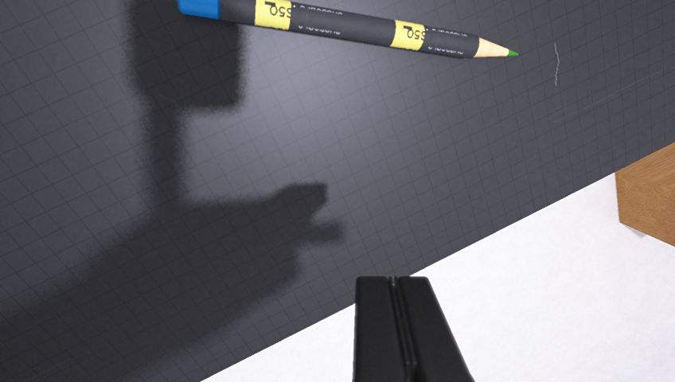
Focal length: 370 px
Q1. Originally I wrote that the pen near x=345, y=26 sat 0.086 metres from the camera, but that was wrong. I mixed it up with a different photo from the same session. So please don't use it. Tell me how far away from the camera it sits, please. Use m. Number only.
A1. 0.142

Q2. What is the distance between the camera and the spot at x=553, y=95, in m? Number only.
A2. 0.184

